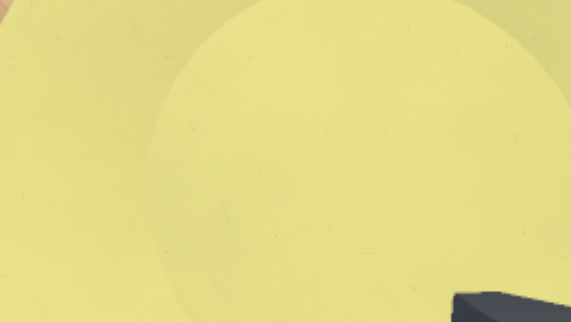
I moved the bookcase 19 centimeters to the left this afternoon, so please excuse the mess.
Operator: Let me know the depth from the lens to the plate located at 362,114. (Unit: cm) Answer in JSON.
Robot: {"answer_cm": 32.7}
